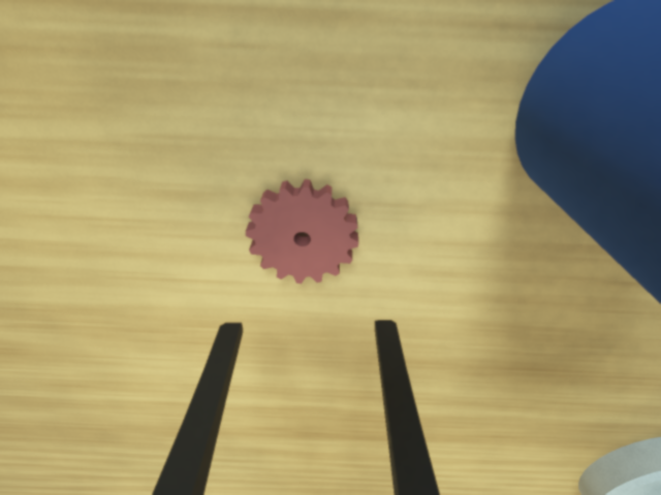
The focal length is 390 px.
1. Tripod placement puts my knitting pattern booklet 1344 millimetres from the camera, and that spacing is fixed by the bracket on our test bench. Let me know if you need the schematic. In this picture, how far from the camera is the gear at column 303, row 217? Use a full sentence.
The distance from the camera to the gear at column 303, row 217 is 142 millimetres.
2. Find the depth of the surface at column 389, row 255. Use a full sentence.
The camera depth at the surface at column 389, row 255 is 159 millimetres.
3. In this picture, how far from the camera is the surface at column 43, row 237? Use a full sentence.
The camera sees the surface at column 43, row 237 at a depth of 158 millimetres.
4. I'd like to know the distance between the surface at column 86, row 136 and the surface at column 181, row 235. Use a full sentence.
The surface at column 86, row 136 and the surface at column 181, row 235 are 47 millimetres apart.
